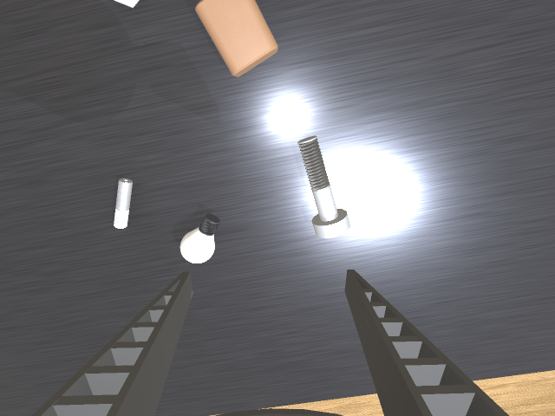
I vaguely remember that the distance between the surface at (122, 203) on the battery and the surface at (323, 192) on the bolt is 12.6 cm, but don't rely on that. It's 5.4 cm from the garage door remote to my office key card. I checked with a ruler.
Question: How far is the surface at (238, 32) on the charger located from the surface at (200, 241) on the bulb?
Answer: 15.6 cm.

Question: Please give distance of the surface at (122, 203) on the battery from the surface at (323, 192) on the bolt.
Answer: 16.8 cm.

